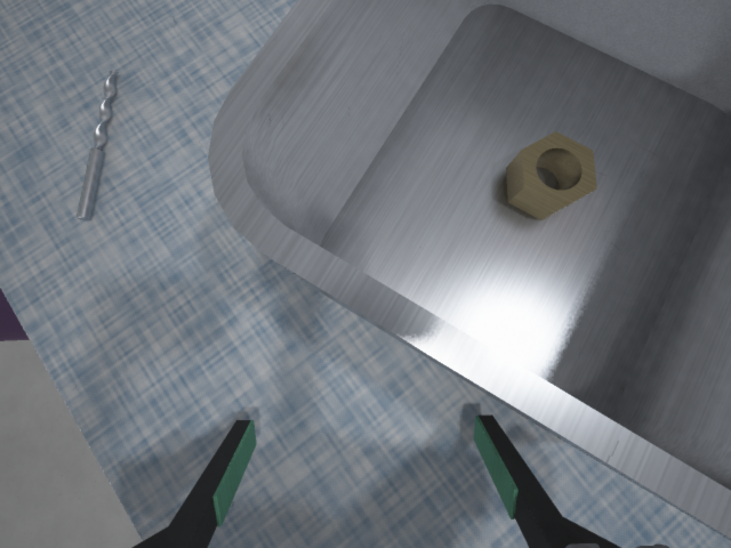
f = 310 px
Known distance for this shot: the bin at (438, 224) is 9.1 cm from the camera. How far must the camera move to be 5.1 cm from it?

4 cm.

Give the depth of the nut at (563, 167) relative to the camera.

8.9 cm.

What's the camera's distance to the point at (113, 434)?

8.5 cm.

